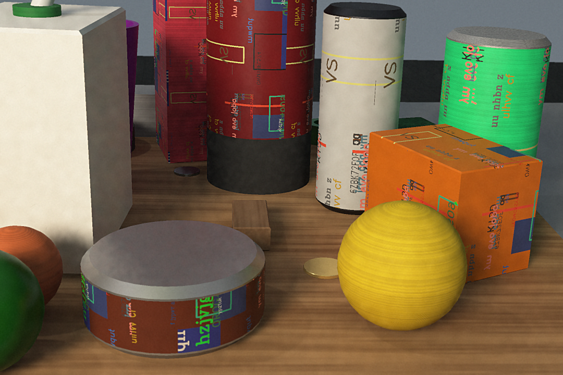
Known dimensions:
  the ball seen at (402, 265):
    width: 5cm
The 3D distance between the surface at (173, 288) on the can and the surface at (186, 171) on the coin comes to 22cm.
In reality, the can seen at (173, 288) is 6.8cm wide.
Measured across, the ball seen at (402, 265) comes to 5cm.
